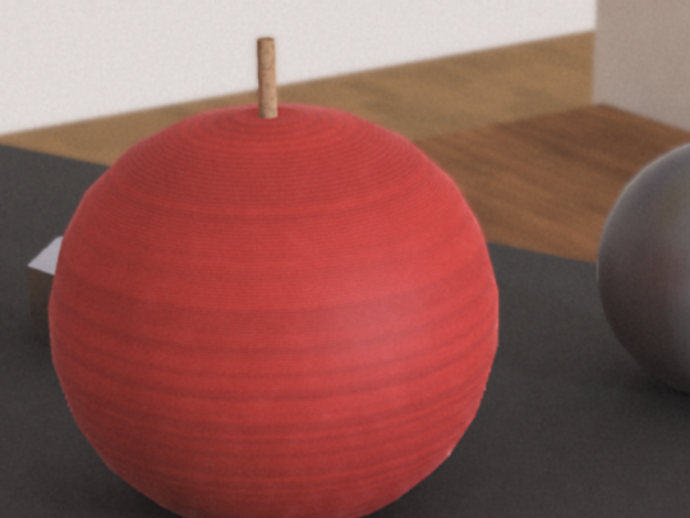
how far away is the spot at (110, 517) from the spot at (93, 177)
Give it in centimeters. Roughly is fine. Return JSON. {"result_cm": 16}
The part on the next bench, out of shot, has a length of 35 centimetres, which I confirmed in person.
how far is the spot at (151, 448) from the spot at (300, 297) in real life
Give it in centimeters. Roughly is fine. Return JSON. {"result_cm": 3}
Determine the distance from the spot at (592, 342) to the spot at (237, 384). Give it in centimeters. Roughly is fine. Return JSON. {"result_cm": 11}
